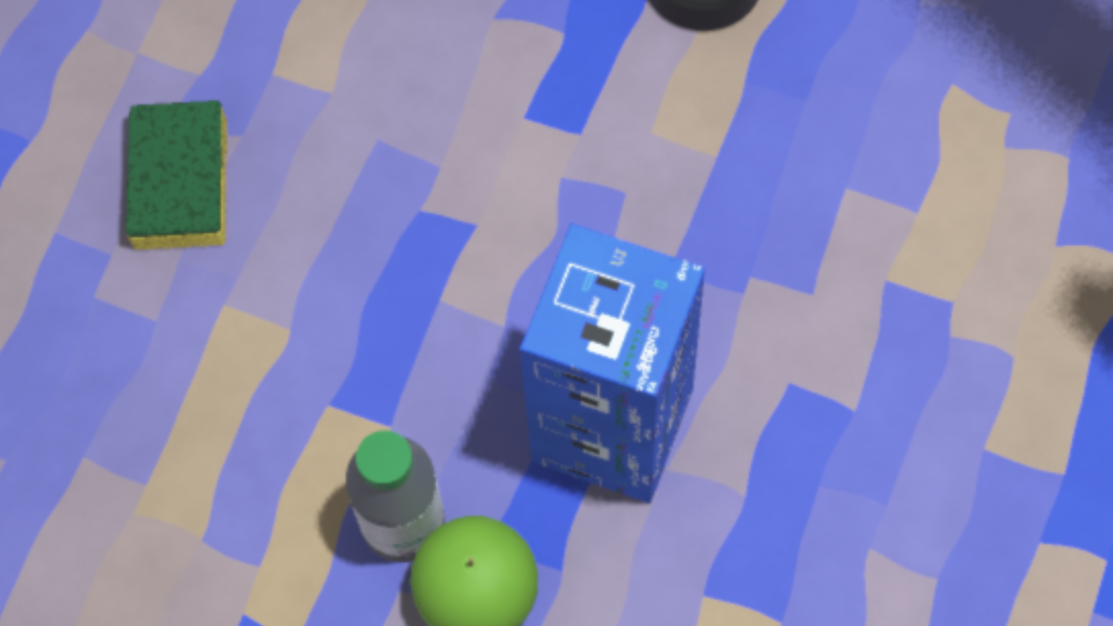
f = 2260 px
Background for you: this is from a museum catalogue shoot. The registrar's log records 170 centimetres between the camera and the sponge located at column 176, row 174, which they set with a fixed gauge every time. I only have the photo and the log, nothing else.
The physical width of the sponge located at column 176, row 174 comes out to 7 centimetres.
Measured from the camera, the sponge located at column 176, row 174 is 170 centimetres away.
